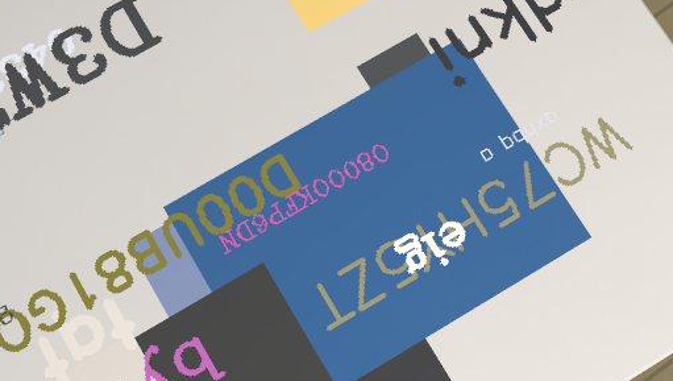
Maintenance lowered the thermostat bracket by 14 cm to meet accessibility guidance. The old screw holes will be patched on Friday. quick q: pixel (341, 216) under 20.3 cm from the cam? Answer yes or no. No
